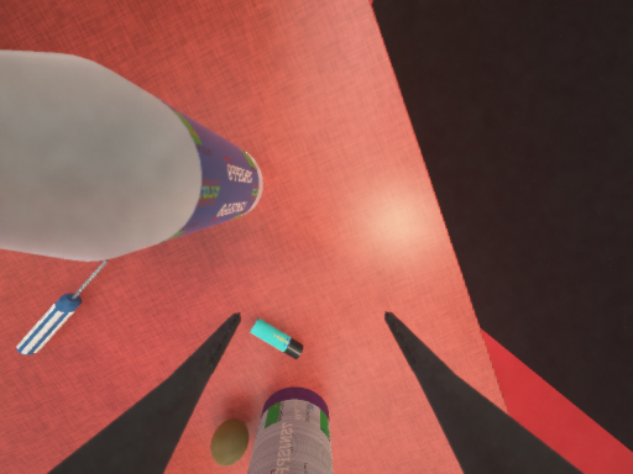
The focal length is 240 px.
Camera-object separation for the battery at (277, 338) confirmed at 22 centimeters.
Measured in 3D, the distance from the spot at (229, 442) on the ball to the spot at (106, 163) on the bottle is 26.3 centimeters.
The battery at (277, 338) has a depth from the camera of 22 centimeters.
